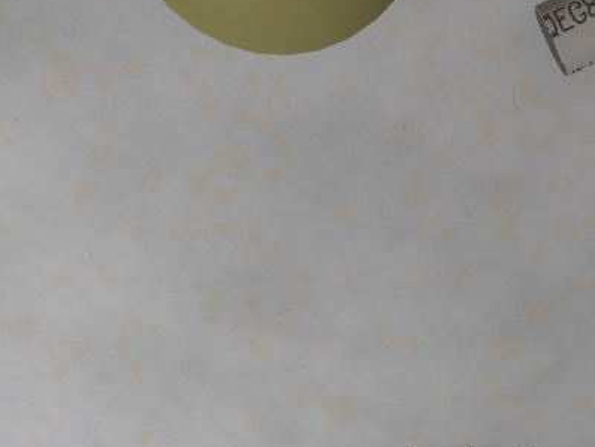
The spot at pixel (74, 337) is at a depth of 26.9 centimeters.
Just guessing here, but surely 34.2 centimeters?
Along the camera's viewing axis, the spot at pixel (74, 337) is 26.9 centimeters out.
